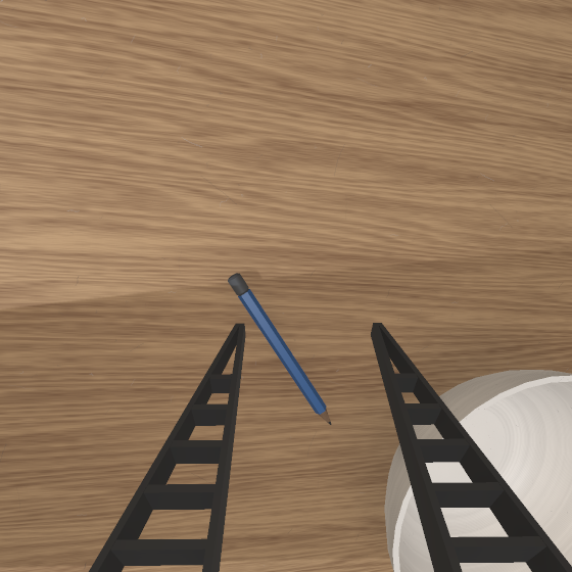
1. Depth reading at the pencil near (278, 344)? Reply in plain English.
Maybe 18.3 centimetres.
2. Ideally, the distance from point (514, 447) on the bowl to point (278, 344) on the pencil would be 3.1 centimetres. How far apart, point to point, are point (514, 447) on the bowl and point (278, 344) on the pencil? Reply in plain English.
About 17.7 centimetres.
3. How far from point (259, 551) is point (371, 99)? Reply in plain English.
Around 26.6 centimetres.
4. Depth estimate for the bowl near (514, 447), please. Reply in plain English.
Looks like 22.8 centimetres.
